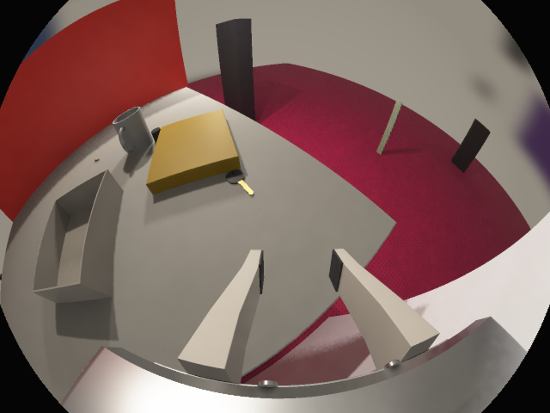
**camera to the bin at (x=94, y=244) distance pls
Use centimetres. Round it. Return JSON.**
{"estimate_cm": 15}

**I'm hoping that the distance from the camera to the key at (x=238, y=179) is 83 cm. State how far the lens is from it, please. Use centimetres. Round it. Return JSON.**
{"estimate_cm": 27}

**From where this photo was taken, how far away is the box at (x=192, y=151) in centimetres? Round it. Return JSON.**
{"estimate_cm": 28}

